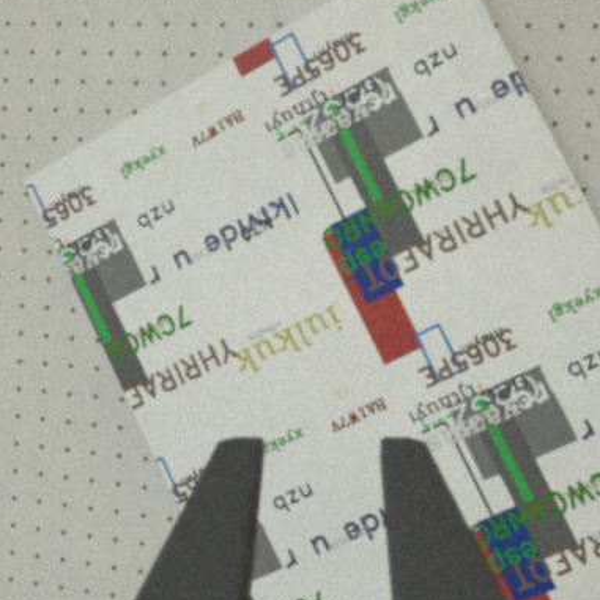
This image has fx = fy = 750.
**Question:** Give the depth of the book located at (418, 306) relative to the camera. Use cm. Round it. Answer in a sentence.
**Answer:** Along the camera's viewing axis, the book located at (418, 306) is 20 centimeters out.

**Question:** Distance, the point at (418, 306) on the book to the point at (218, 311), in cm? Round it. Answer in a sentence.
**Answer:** The vector from the point at (418, 306) on the book to the point at (218, 311) has a length of 6 centimeters.

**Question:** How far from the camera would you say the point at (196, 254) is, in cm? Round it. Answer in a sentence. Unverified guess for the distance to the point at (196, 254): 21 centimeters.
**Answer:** Along the camera's viewing axis, the point at (196, 254) is 22 centimeters out.

